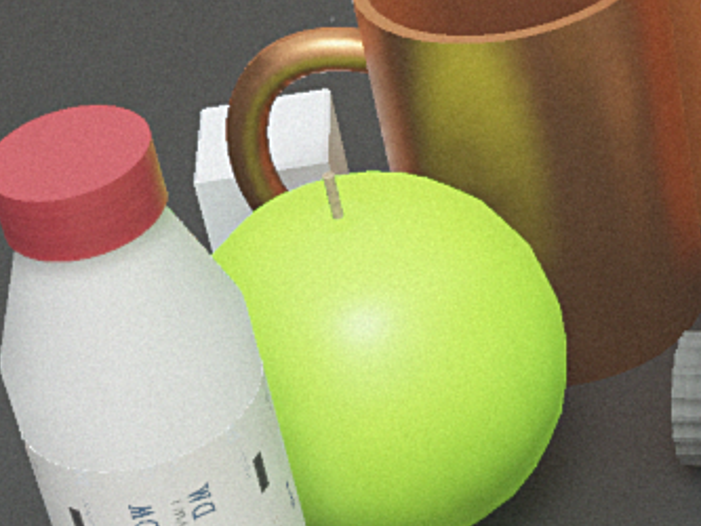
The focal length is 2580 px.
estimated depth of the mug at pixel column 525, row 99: 54.4 cm
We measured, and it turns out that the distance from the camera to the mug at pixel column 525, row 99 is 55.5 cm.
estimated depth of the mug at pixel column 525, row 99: 55.5 cm
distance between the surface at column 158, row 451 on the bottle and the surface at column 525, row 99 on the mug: 13 cm
